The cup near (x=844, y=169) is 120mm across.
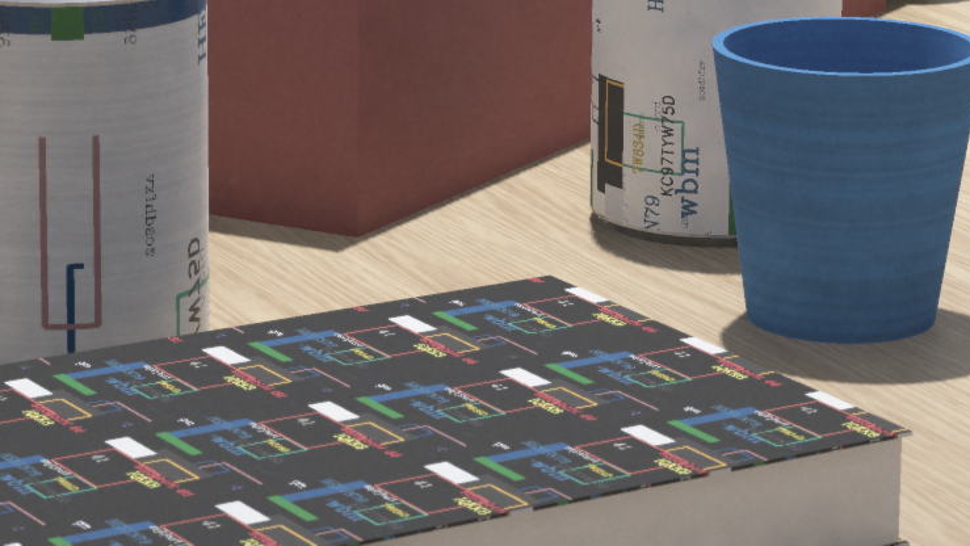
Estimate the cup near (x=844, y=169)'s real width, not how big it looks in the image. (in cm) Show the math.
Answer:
Actual size = 12.0 cm (from the question)
No estimate is needed, so the answer is 12.0 cm.
